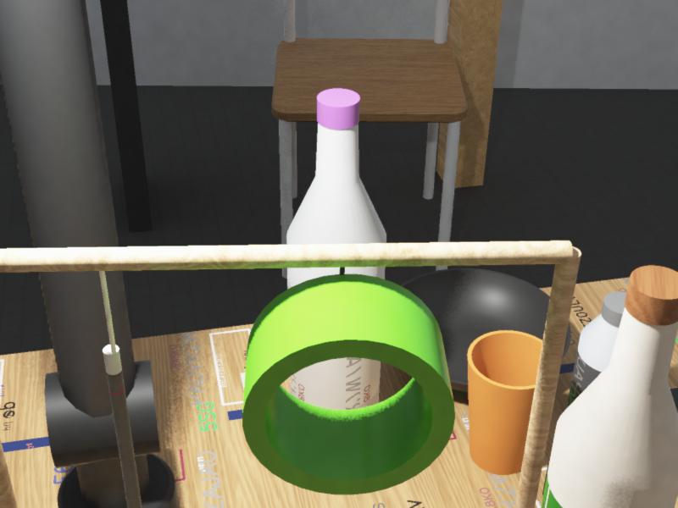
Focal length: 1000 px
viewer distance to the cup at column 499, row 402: 29.8in
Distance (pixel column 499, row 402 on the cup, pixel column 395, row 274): 68in
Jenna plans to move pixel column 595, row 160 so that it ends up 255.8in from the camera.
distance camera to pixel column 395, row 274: 97.8in
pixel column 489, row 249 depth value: 17.9in
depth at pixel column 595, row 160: 117.3in
